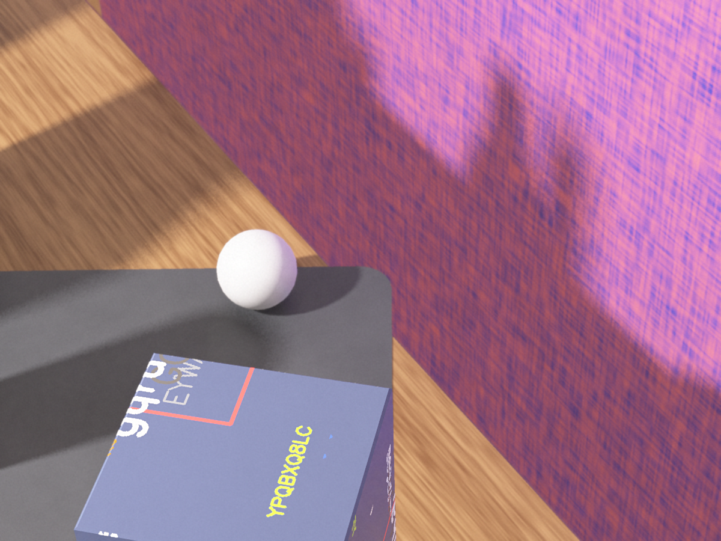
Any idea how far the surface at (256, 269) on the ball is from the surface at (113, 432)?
104 mm
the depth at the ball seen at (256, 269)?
761 mm
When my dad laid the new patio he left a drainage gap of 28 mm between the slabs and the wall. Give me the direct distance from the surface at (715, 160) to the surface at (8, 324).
412 mm
